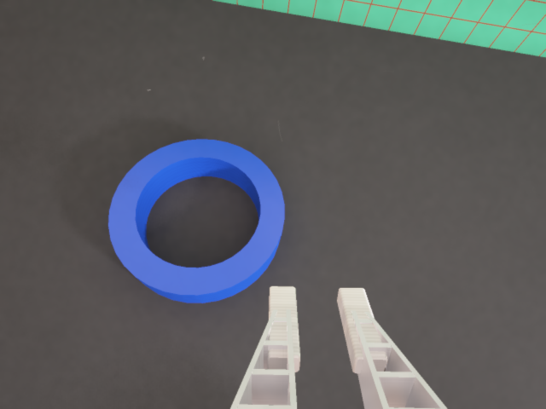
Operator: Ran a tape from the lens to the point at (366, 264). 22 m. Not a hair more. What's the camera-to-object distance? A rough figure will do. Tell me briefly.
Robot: That 22 m doesn't fit this picture. I'd estimate 22 centimetres.
